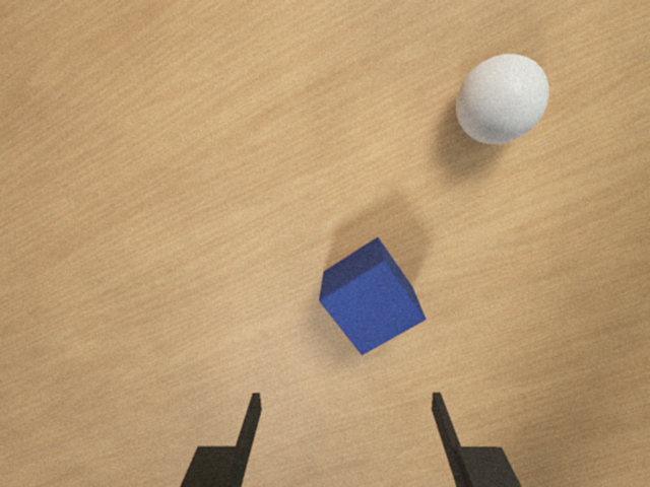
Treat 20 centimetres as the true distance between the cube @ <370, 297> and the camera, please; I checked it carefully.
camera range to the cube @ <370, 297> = 20 centimetres
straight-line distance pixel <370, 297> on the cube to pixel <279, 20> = 16.3 centimetres
